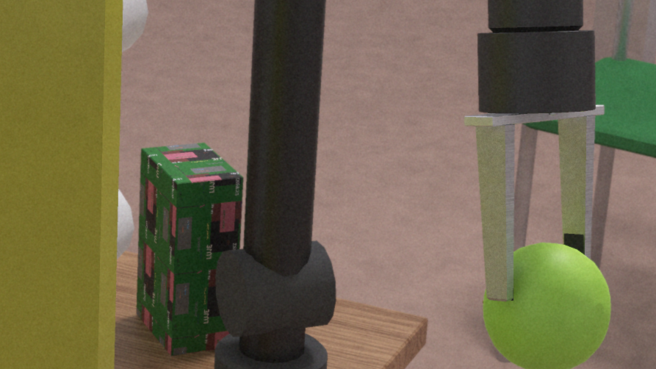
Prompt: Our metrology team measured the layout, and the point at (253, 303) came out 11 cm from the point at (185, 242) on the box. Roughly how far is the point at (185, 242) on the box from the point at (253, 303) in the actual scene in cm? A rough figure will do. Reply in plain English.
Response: It comes to 11 cm.

